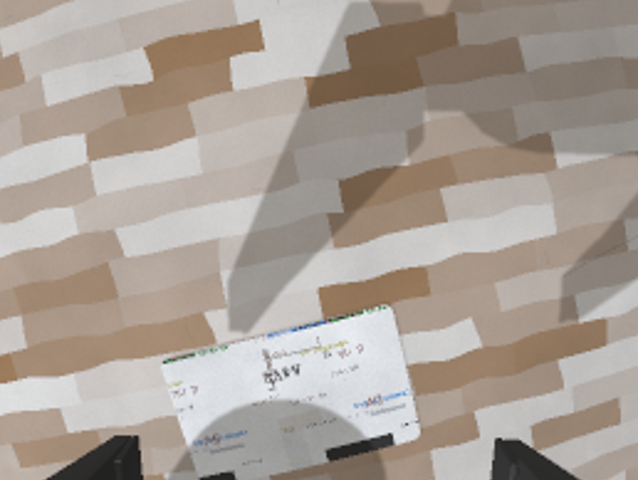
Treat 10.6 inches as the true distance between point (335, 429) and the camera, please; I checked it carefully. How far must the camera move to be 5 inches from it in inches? 5.6 inches
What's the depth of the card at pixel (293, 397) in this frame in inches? Roughly 10.5 inches
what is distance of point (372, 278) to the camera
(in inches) Roughly 10.4 inches
